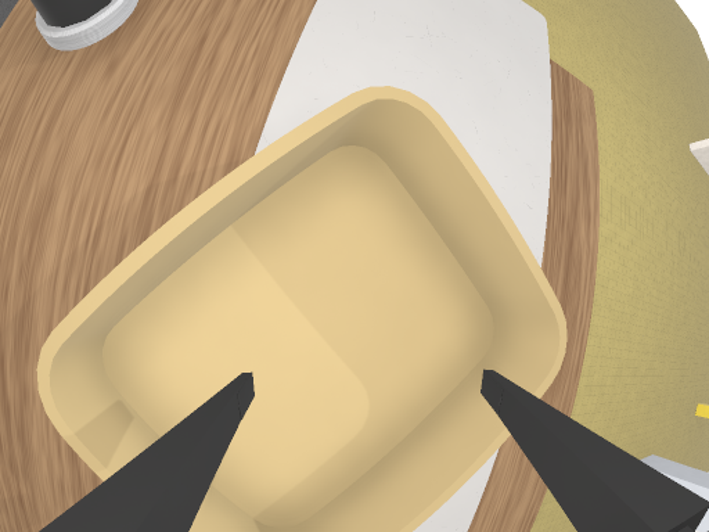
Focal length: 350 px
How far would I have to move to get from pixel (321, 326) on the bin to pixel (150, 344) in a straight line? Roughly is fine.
4 inches
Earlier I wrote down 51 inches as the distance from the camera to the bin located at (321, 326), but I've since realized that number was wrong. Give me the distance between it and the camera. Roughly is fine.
9 inches
